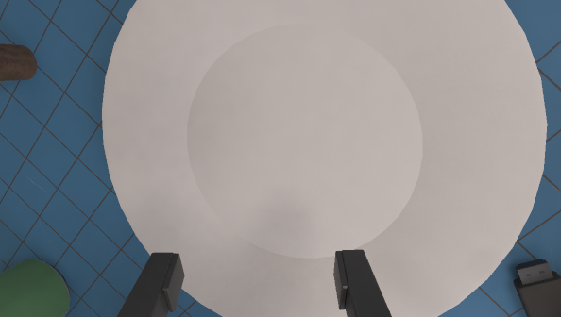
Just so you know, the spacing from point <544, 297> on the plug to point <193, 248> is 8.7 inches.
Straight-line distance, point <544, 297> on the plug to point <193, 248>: 8.7 inches.
